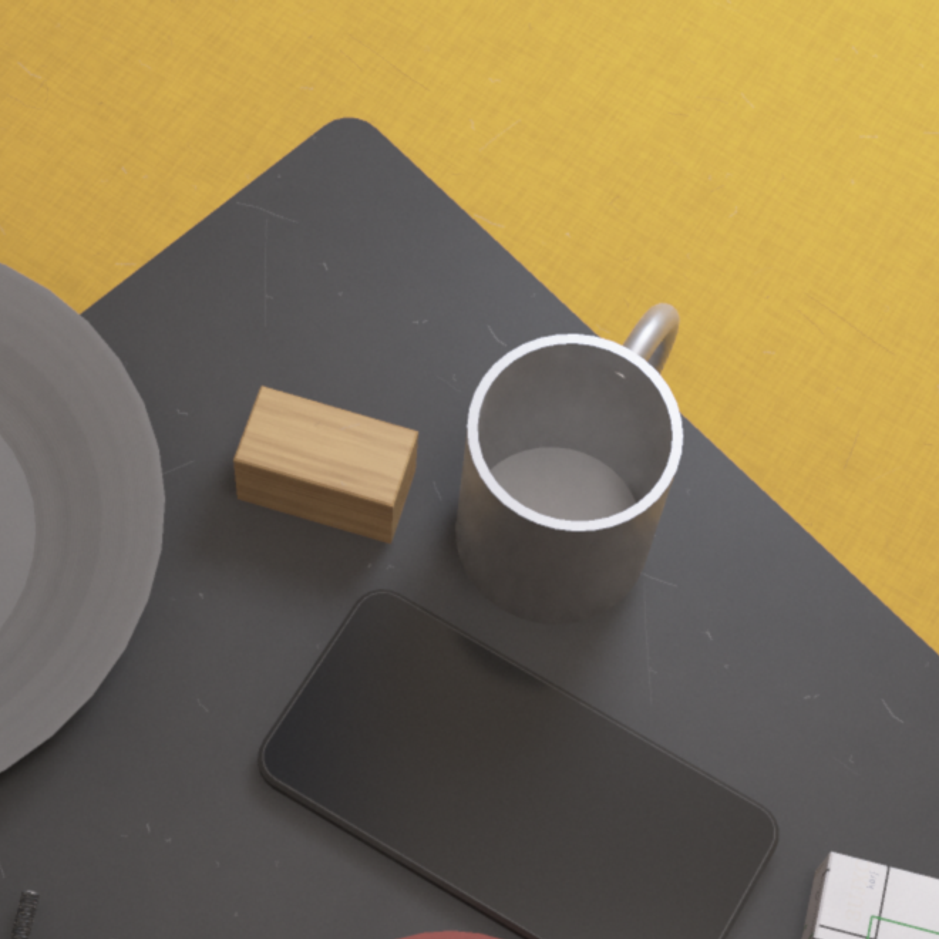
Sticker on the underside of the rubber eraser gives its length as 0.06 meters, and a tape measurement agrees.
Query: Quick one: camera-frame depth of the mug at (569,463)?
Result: 0.792 meters.
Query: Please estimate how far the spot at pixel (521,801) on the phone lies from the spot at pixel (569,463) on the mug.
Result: 0.123 meters.
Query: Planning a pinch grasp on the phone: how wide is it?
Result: 0.077 meters.
